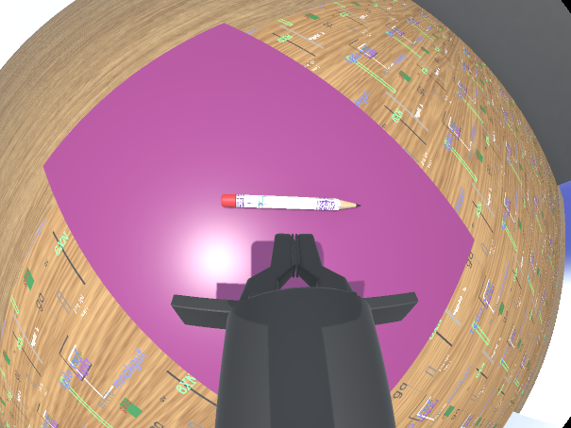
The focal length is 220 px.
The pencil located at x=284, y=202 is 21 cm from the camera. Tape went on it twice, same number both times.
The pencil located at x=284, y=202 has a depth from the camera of 21 cm.
